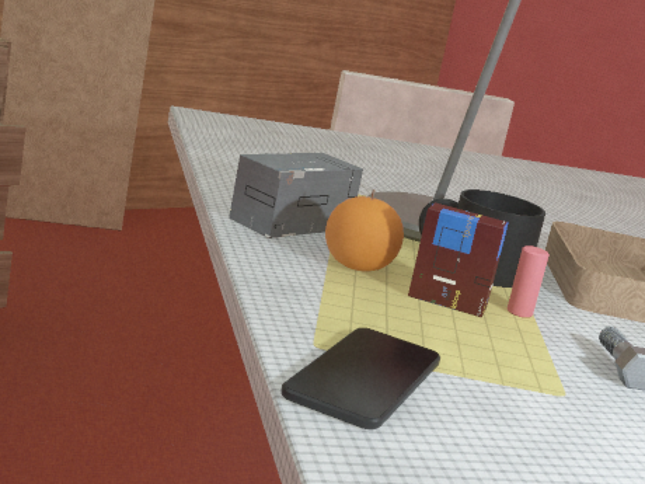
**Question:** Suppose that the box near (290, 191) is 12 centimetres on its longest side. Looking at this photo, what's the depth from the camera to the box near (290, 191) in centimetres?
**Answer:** 87.3 centimetres from the camera.

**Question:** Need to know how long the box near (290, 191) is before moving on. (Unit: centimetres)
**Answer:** It's 12 centimetres, as stated.

